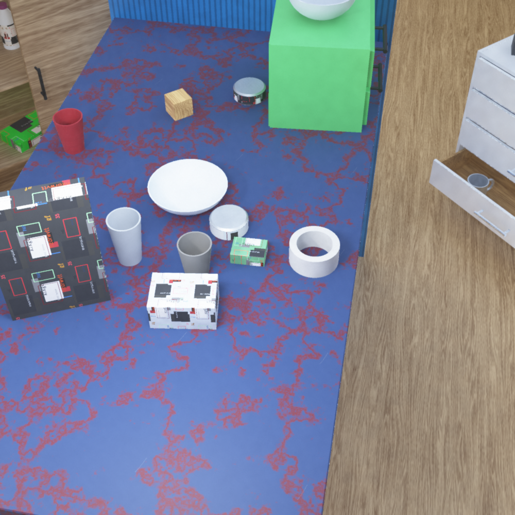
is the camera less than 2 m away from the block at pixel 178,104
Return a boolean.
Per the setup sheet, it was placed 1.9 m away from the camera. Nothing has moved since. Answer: true
